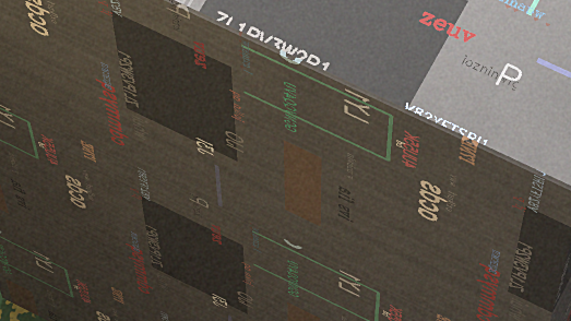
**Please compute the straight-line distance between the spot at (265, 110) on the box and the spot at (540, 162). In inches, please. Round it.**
Around 3 inches.

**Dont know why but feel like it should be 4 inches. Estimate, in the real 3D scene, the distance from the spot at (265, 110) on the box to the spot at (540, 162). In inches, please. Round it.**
About 3 inches, straight-line.

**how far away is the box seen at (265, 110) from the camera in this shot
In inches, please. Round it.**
It's 23 inches away.

